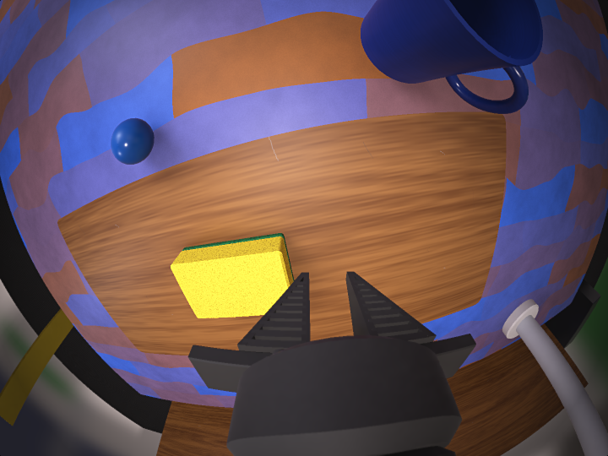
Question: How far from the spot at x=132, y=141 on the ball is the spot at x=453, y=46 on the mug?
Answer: approximately 0.21 m

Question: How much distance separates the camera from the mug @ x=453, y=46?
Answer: approximately 0.069 m

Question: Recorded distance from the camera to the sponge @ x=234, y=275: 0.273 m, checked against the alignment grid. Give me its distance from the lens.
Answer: 0.273 m

